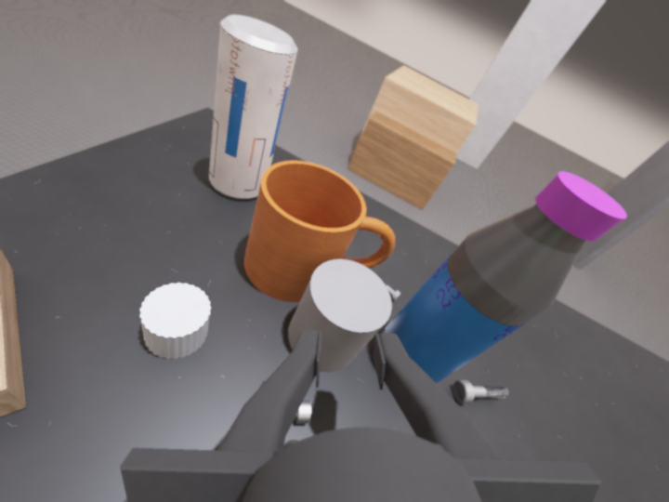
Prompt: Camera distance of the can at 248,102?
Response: Depth: 22.6 centimeters.

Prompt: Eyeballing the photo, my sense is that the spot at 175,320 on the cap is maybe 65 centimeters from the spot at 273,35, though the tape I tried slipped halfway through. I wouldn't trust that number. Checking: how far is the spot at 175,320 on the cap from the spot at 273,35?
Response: It comes to 19.8 centimeters.

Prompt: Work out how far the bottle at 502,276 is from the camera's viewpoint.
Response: It's roughly 14.4 centimeters from the lens.

